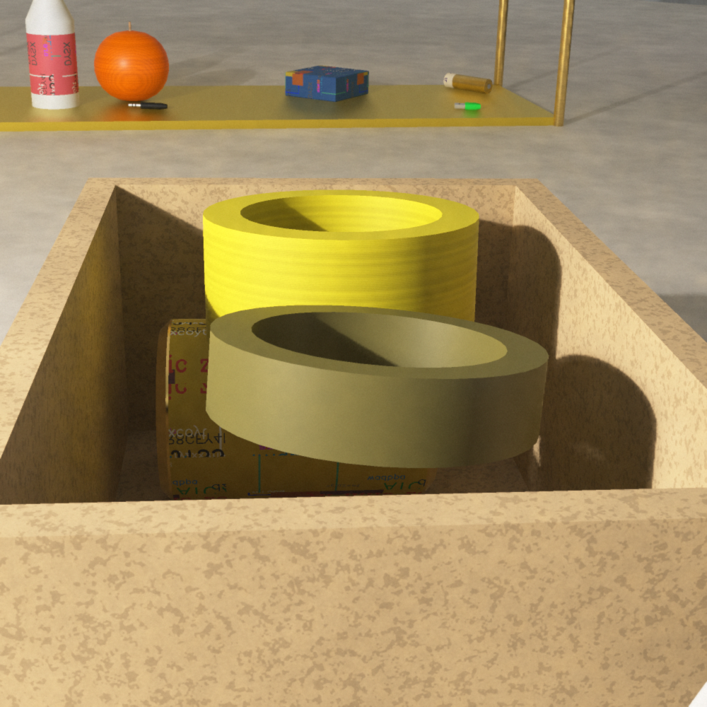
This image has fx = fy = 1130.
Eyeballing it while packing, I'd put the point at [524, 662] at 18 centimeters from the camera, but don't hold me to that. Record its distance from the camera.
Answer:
24.4 centimeters
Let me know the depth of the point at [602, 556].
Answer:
23.6 centimeters
